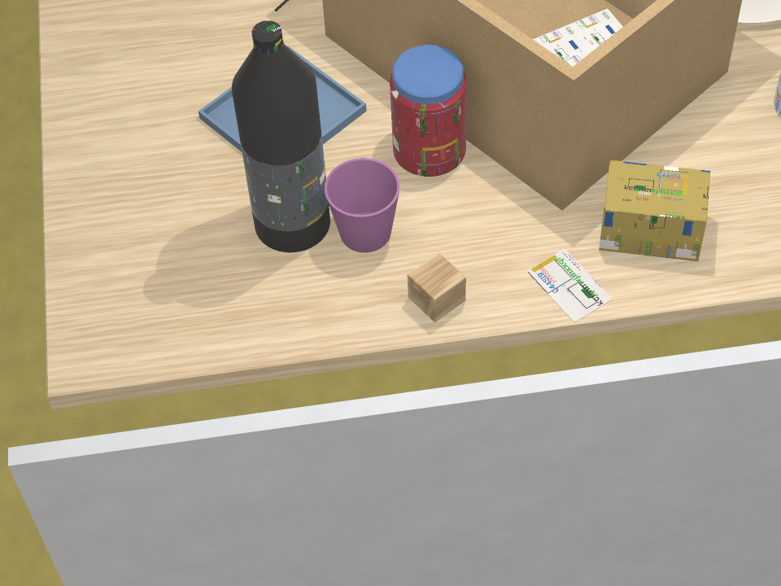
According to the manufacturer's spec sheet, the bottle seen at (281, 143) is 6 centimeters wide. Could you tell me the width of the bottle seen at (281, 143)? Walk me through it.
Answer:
Actual size ≈ 6.0 cm (as stated)
So the width is 6.0 cm.
